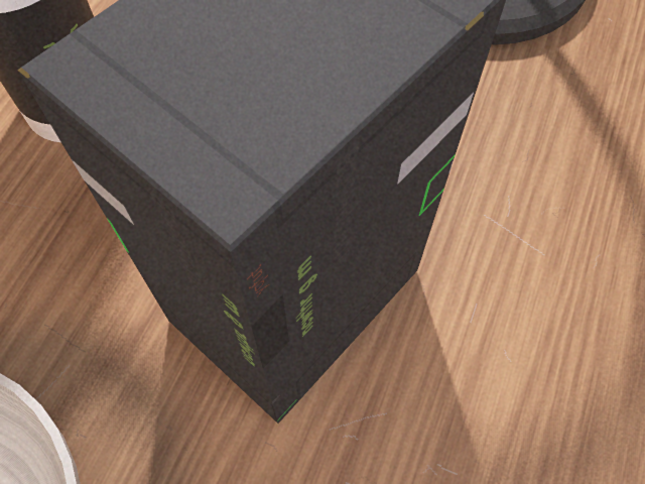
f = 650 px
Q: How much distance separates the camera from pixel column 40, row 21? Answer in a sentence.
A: It's roughly 264 millimetres from the lens.
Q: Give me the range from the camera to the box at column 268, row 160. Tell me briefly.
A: Around 131 millimetres.
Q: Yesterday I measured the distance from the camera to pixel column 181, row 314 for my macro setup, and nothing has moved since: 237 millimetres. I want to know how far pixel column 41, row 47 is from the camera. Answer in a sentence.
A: The depth is 274 millimetres.
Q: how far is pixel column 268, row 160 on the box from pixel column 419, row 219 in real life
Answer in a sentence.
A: It comes to 112 millimetres.
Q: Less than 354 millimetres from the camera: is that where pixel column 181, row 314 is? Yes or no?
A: yes
